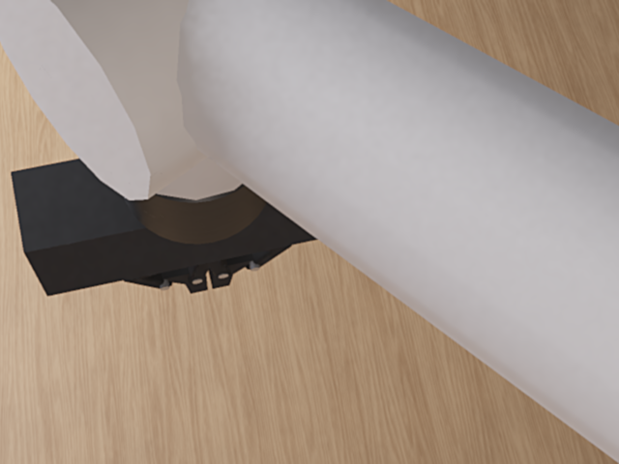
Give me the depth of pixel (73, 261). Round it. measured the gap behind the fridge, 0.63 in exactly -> 16 in
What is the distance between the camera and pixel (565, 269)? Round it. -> 8 in
